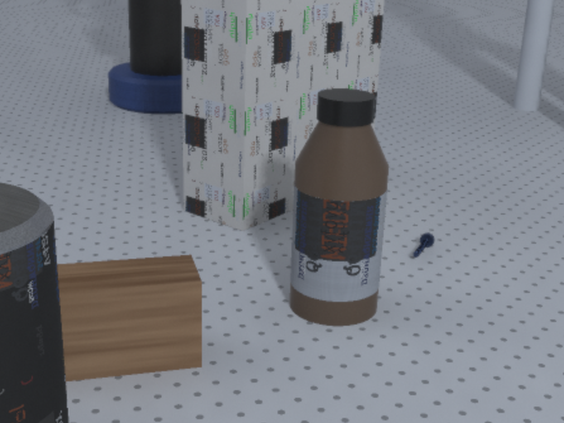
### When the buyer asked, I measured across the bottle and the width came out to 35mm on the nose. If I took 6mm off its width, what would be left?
29mm

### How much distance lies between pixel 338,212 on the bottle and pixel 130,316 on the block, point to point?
roughly 85mm

